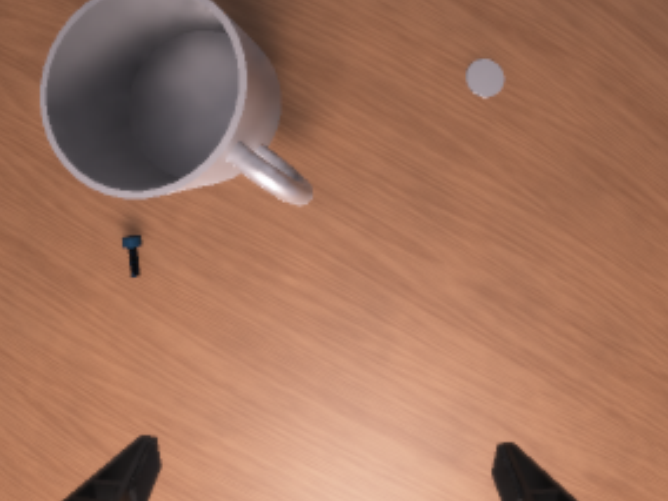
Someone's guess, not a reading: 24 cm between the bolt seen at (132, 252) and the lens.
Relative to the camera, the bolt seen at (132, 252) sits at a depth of 30.9 cm.
